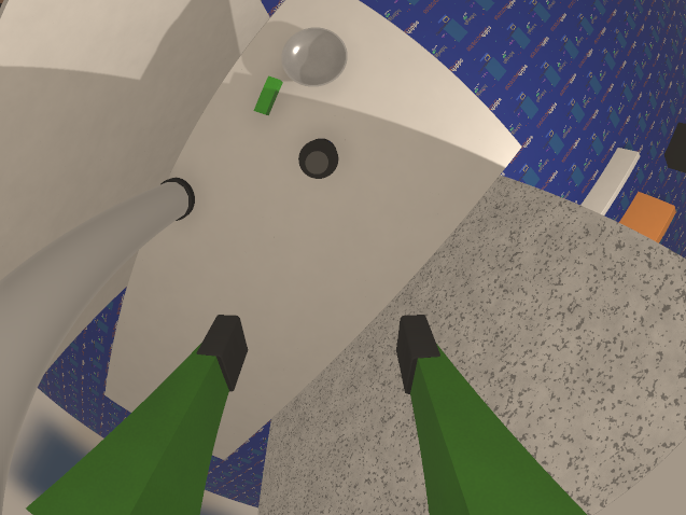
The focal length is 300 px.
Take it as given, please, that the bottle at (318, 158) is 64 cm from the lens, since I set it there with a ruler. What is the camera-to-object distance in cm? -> 64 cm
